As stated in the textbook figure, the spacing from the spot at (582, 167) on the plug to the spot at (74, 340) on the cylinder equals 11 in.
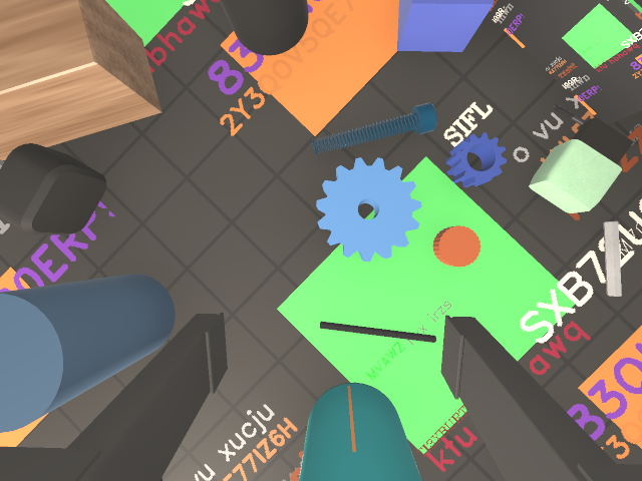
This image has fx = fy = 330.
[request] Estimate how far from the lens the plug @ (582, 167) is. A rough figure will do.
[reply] It's 8 in away.
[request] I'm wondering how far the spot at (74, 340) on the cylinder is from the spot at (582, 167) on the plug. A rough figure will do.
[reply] It comes to 11 in.
